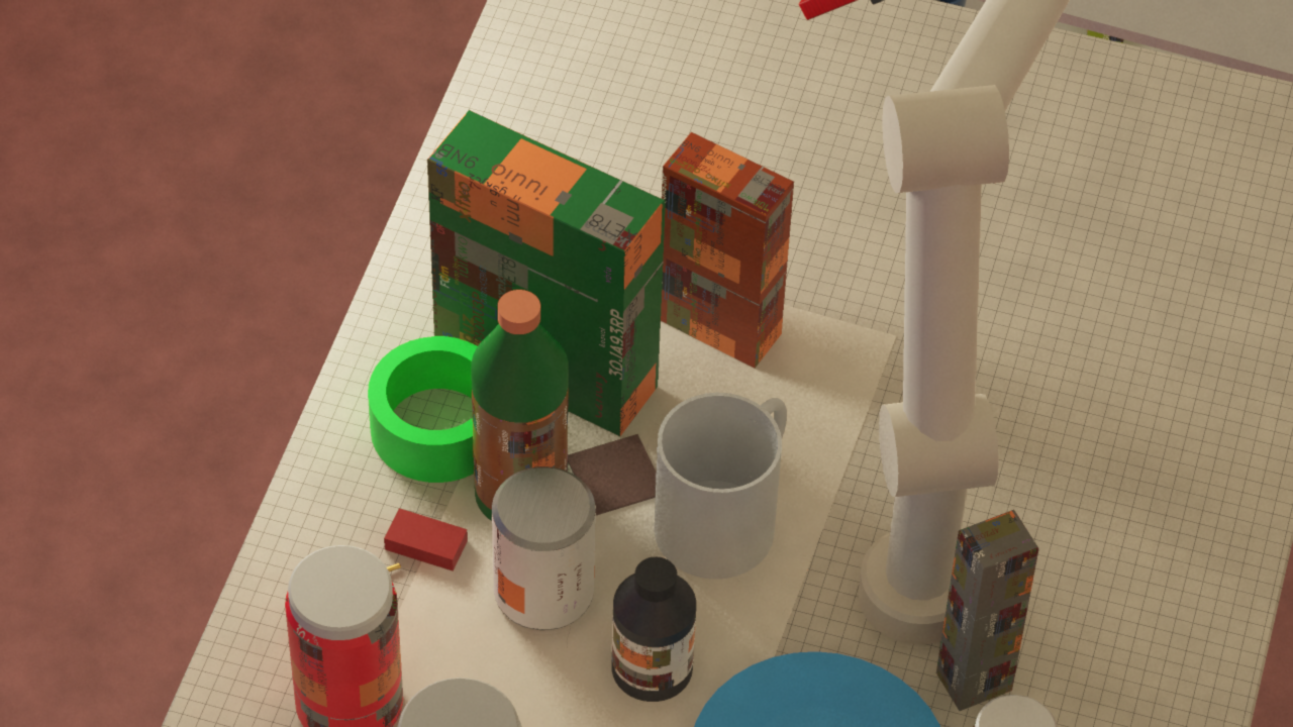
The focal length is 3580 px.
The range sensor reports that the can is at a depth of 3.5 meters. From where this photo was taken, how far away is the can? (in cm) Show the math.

Depth ≈ 350.0 cm (as stated)
Answer: 350.0 cm
